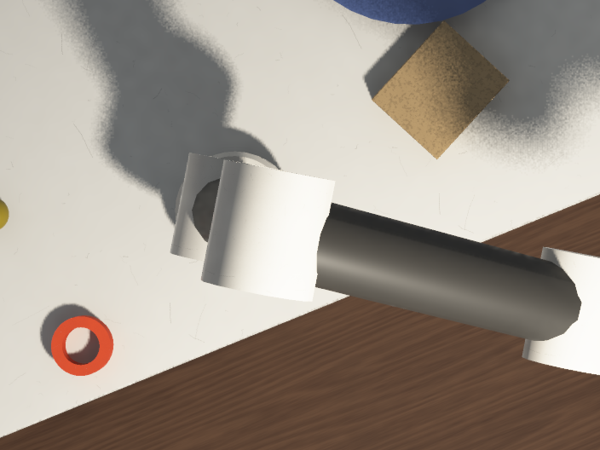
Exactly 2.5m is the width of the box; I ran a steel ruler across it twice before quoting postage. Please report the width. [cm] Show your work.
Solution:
2.5m can't be right, so I'll go by the picture.
Depth ≈ 198.1 cm
Endpoints: (404, 129), (476, 50)
Size in the image = sqrt((476 - 404)^2 + (129 - 50)^2) = 107 px
Focal length ≈ 2330 px
Real size = depth * size in the image / focal length = 198.1 * 107 / 2330 = 9.1 cm
